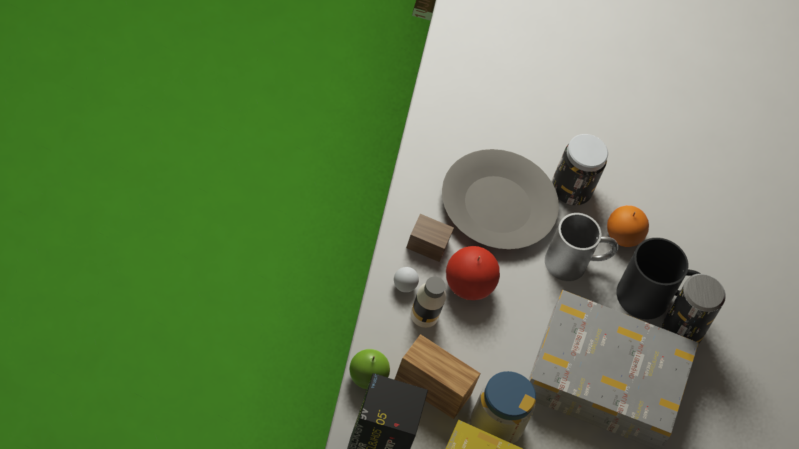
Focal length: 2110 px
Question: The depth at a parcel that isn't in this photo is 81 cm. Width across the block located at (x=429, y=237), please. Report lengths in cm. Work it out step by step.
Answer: Distance from the camera: about 322.1 cm
Opposite edges: (412, 230), (446, 244)
Apparent size = sqrt((446 - 412)^2 + (244 - 230)^2) = 37 px
True size = distance from the camera * apparent size / focal length = 322.1 * 37 / 2110 = 5.6 cm
